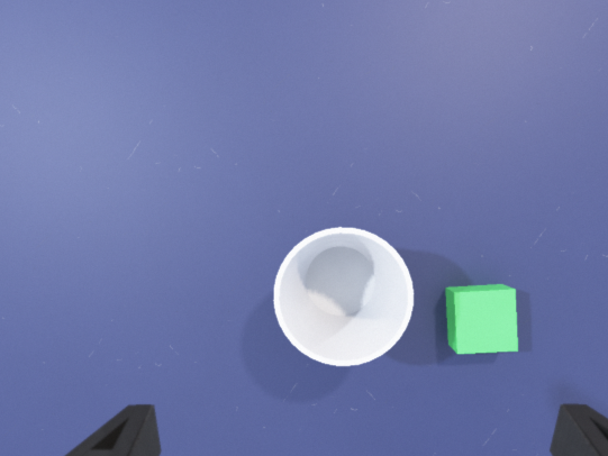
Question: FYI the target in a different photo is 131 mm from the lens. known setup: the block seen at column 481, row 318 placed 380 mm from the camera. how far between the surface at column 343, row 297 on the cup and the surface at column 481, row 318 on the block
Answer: 113 mm.

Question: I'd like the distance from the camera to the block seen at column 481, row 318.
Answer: 380 mm.

